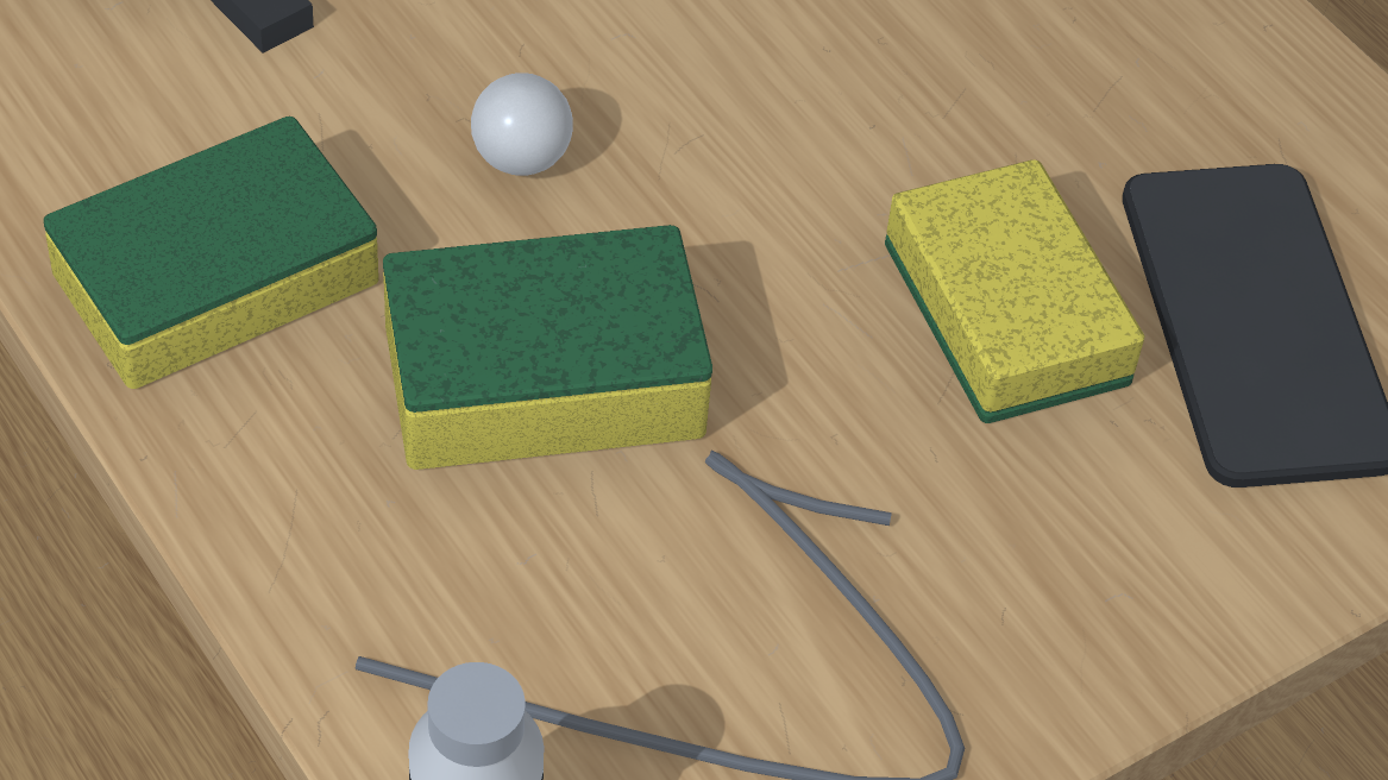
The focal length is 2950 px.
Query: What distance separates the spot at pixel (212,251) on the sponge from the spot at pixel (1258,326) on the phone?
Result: 393 mm.
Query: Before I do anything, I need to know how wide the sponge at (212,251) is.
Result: 75 mm.
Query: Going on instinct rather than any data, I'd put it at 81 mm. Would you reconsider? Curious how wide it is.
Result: 75 mm.
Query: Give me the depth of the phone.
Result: 1112 mm.
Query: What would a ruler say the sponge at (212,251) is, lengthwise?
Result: 111 mm.
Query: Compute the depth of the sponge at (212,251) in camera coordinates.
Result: 1092 mm.
